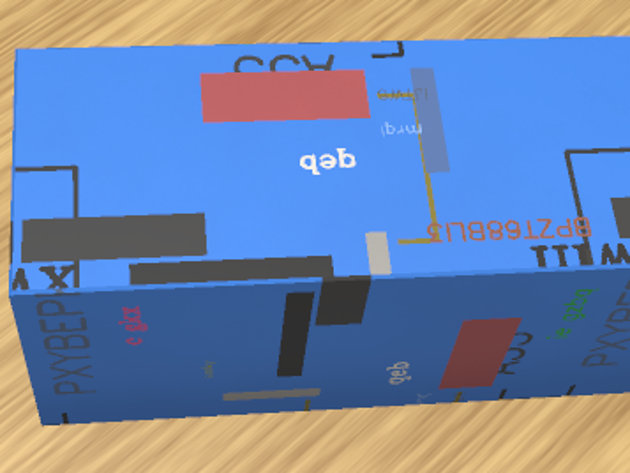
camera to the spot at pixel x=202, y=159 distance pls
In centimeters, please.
The spot at pixel x=202, y=159 sits about 32.9 centimetres away.
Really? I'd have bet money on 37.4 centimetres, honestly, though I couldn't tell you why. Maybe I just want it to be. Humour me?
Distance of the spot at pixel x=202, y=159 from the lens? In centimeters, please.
Estimated at 32.9 centimetres.
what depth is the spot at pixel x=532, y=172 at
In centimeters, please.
Approximately 33.5 centimetres.
